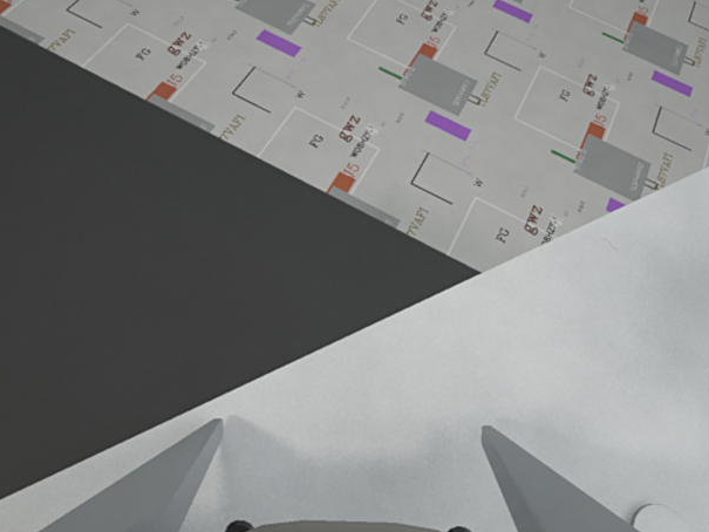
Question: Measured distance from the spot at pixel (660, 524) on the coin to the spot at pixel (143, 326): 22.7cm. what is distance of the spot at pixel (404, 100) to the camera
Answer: 141.6cm

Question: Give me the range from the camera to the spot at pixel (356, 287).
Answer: 24.5cm

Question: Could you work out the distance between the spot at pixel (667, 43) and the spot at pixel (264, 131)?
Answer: 127.2cm

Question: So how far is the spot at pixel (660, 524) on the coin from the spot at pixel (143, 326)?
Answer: 22.7cm

